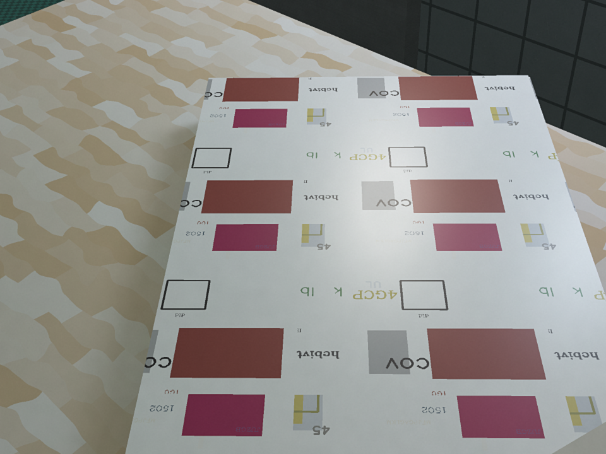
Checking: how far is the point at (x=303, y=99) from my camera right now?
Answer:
about 406 mm
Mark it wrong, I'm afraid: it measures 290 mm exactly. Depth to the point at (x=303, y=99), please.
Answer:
290 mm
